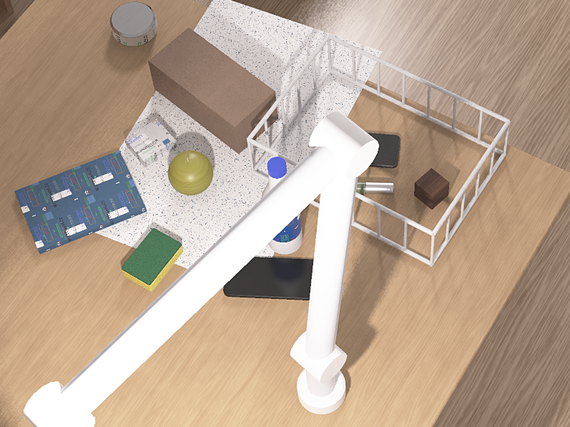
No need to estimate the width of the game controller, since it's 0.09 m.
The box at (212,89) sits 2.48 m from the camera.
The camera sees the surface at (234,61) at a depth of 2.5 m.
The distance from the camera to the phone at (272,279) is 2.36 m.
